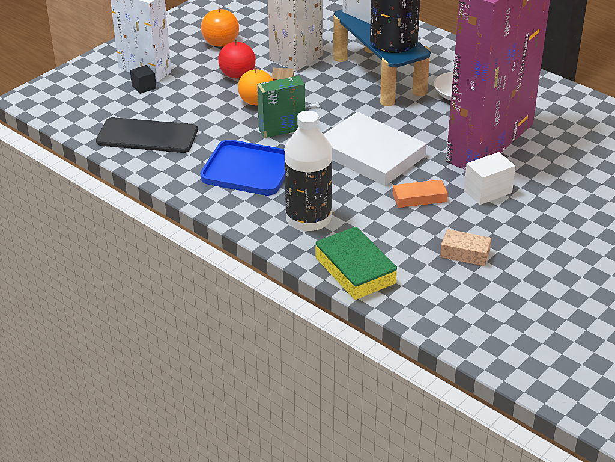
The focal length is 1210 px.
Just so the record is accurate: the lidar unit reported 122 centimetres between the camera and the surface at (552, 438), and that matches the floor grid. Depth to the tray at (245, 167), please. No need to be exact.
approximately 155 centimetres

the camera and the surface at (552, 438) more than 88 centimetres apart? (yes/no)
yes

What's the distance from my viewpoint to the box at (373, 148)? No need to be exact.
approximately 155 centimetres

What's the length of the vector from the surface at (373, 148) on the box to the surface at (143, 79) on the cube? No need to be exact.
approximately 36 centimetres

